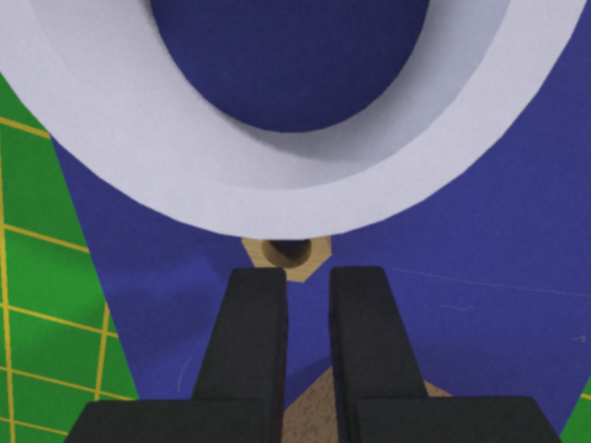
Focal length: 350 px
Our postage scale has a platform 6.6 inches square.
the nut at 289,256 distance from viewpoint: 4.9 inches.
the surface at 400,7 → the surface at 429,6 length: 0.3 inches.
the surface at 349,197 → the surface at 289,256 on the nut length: 2.4 inches.
